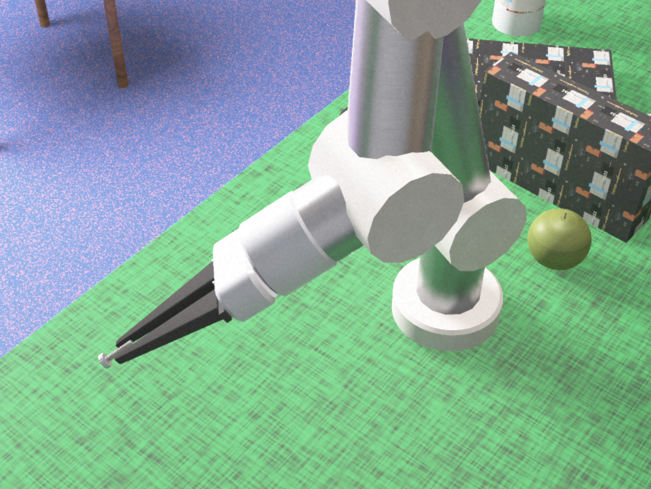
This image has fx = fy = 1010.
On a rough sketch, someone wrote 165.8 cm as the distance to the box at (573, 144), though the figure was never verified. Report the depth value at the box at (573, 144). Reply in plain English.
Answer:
The depth at the box at (573, 144) is 119.6 cm.
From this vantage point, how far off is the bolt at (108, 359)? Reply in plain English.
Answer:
The bolt at (108, 359) sits 91.4 cm from the camera.
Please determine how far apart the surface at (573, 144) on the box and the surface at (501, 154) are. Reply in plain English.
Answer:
The 3D distance between the surface at (573, 144) on the box and the surface at (501, 154) comes to 11.5 cm.
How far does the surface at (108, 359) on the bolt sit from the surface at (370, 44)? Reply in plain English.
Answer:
Measured point to point, the surface at (108, 359) on the bolt and the surface at (370, 44) are 37.2 cm apart.
